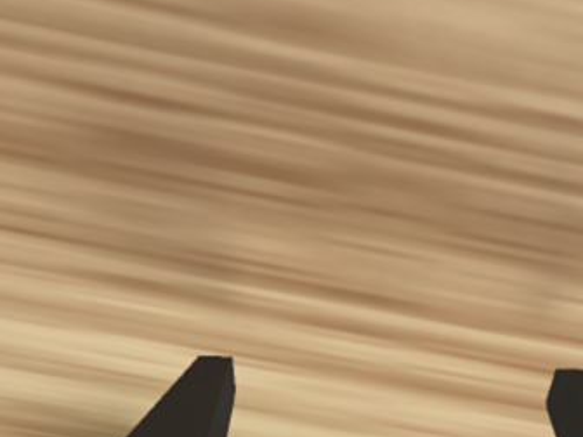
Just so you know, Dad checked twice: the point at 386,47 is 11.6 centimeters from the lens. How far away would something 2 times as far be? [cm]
23.2
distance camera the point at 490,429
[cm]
16.5
